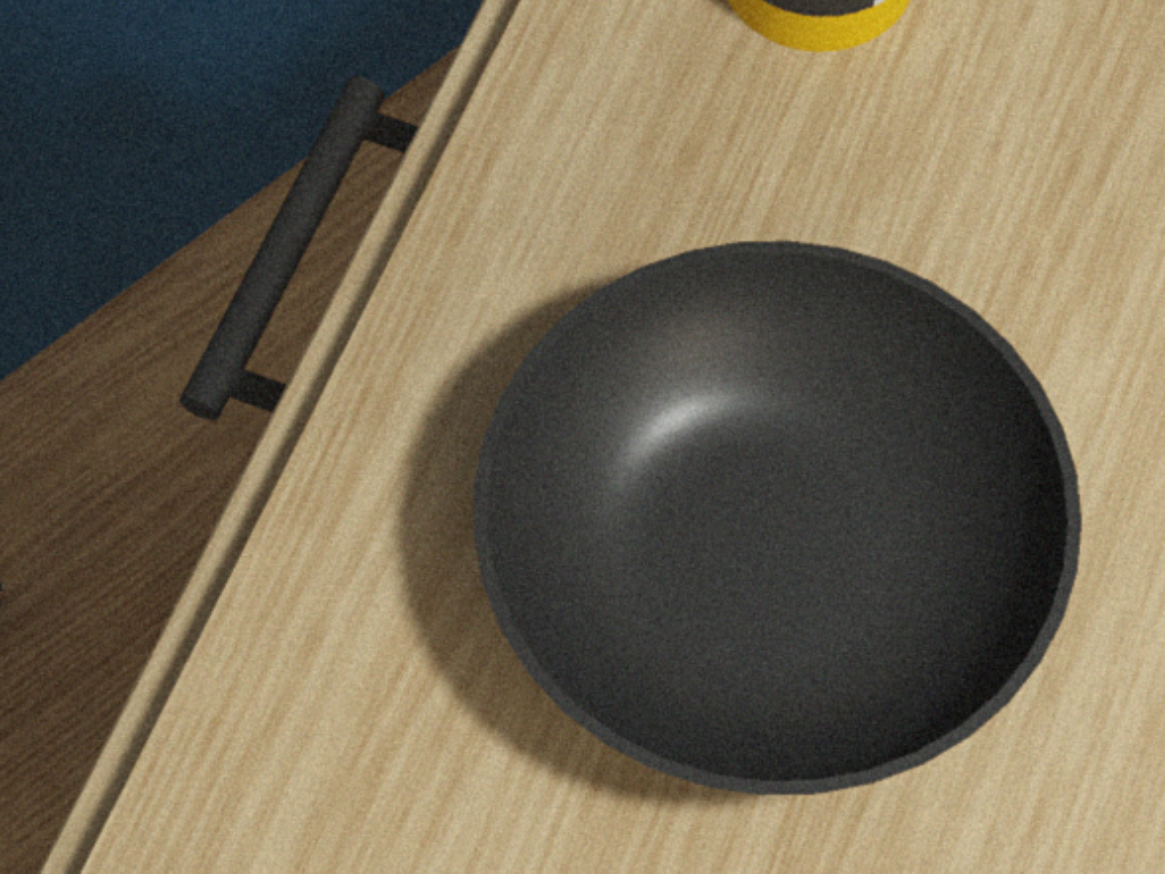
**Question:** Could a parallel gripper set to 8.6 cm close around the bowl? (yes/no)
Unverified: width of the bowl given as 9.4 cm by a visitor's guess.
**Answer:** no

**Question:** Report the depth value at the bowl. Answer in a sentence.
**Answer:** In camera coordinates, the bowl has a depth of 60.3 cm.

